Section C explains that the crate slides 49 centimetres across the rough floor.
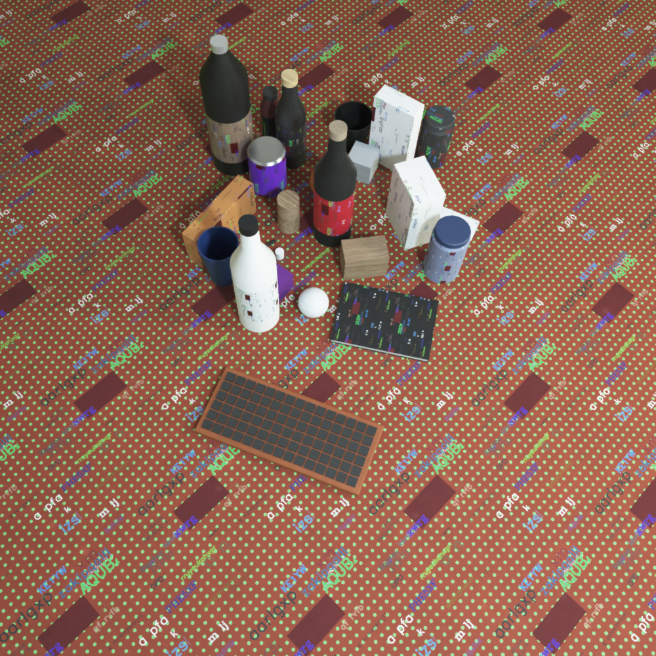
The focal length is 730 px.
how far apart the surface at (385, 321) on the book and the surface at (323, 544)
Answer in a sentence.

The distance is about 41.7 centimetres.

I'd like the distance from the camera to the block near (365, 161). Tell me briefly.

Estimated at 146.8 centimetres.

